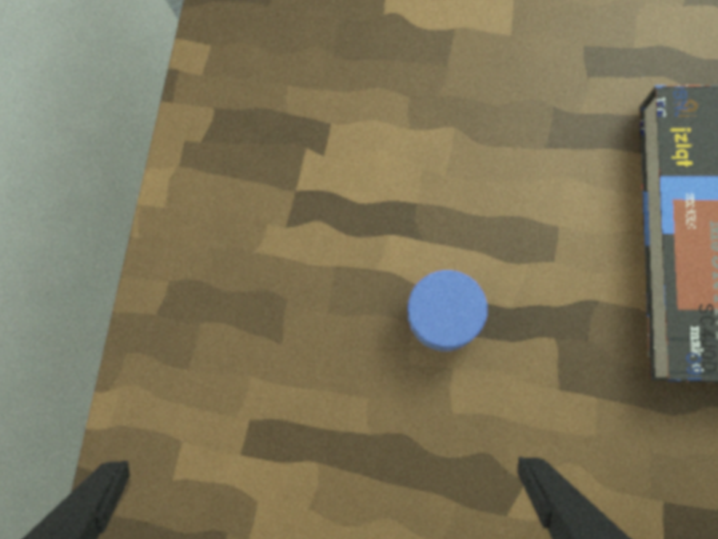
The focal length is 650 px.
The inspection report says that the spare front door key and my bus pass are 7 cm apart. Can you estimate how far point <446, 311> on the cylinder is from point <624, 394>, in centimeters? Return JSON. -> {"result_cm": 8.3}
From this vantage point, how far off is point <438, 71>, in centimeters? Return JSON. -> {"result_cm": 30.9}
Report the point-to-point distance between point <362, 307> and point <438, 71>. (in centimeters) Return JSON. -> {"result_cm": 11.7}
